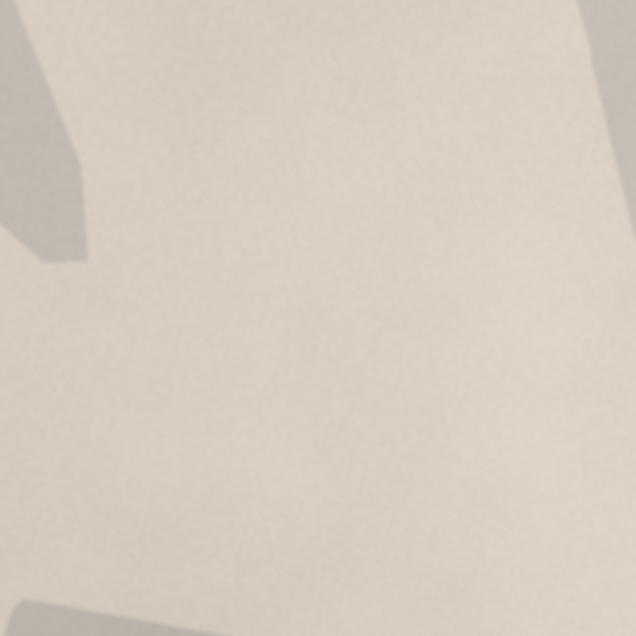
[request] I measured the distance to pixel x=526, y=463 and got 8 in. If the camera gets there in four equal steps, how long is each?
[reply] That would be 2 in.
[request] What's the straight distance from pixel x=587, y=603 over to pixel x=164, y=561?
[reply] It comes to 2.5 in.
